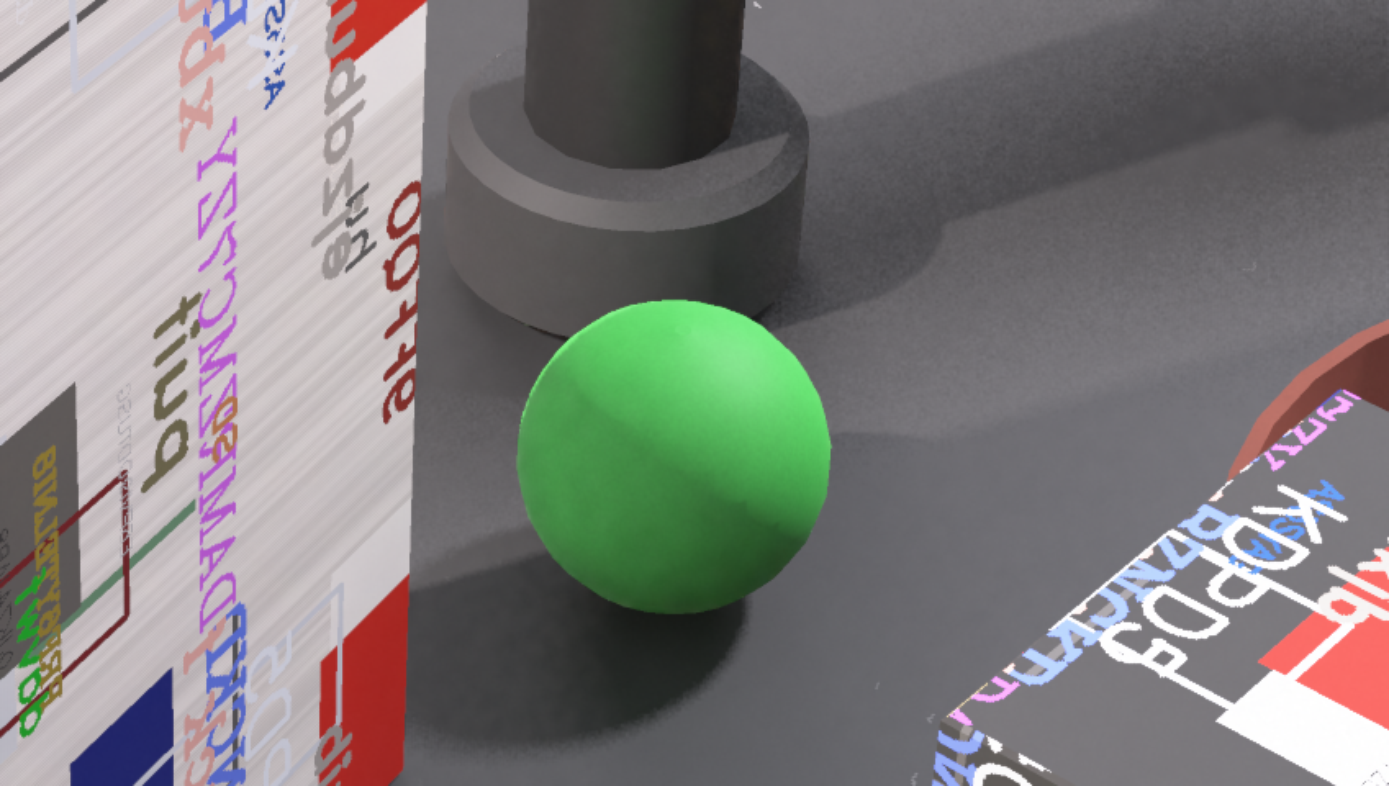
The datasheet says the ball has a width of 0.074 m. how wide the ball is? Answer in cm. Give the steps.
Actual span: about 7.4 cm, as given
There's nothing to calculate: the width is 7.4 cm.
